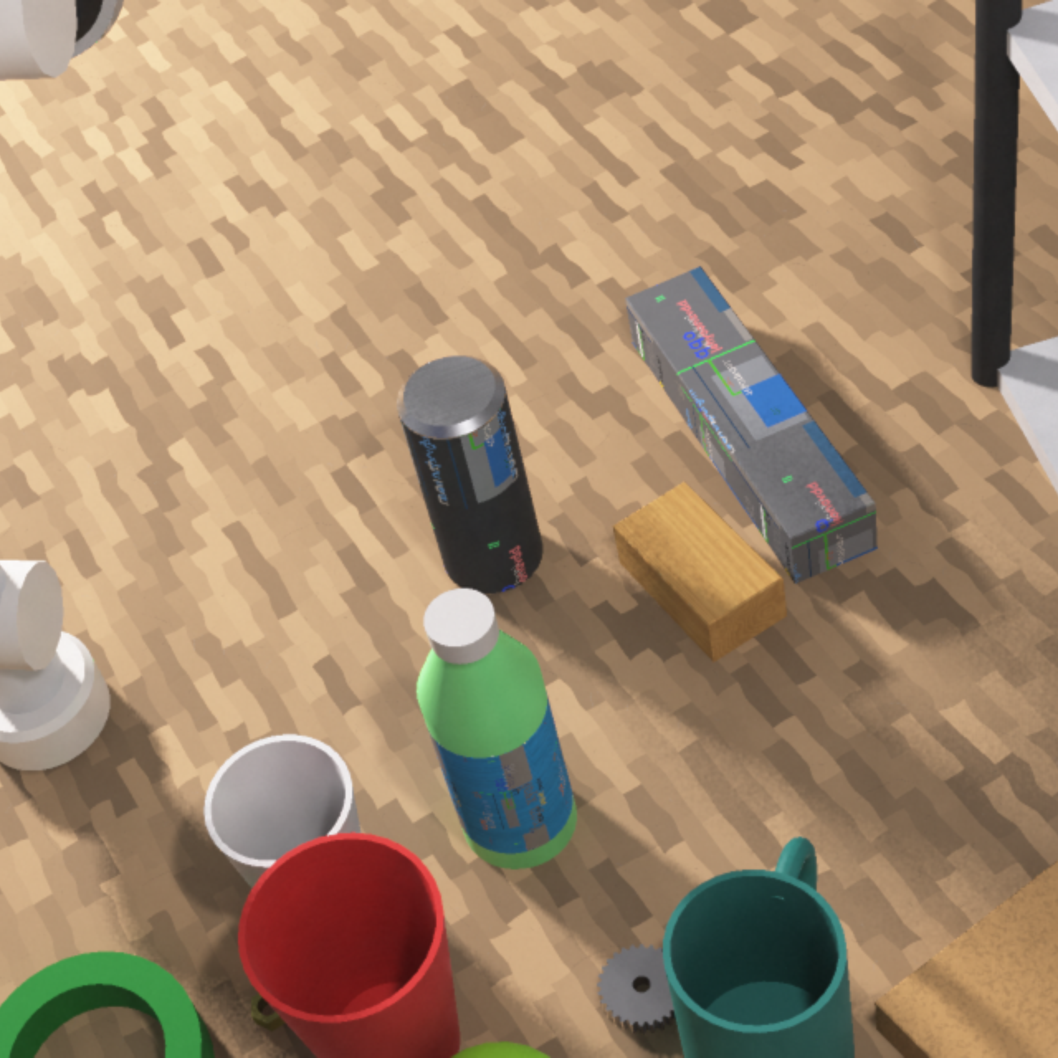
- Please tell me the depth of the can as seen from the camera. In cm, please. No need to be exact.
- Approximately 101 centimeters.
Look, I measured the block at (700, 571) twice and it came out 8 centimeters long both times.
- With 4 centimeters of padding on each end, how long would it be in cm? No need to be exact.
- 16 centimeters.
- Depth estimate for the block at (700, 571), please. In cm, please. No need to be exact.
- Approximately 96 centimeters.
